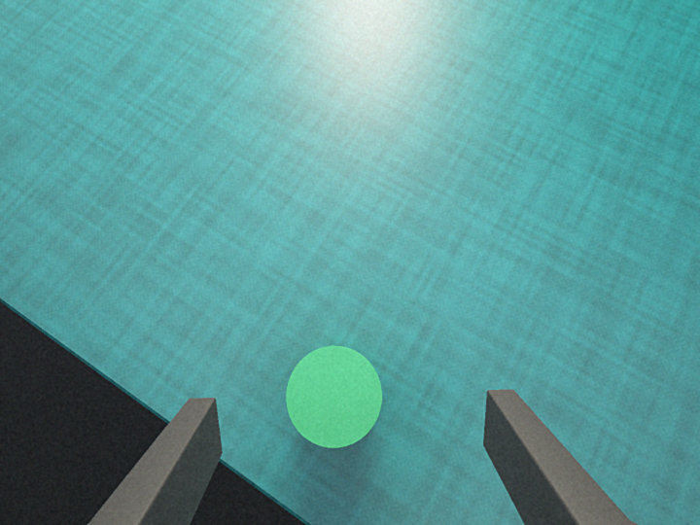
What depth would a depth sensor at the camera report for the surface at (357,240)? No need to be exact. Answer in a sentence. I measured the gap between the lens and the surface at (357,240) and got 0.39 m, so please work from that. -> In camera coordinates, the surface at (357,240) has a depth of 0.39 m.
